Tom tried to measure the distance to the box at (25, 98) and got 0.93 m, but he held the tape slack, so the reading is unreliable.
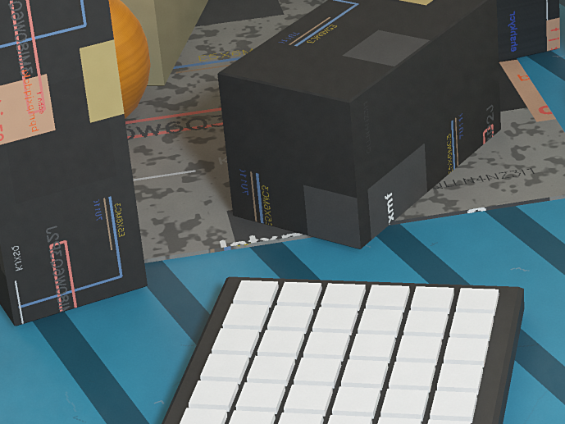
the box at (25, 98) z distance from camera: 0.808 m.
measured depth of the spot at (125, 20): 0.978 m.
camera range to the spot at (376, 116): 0.87 m.
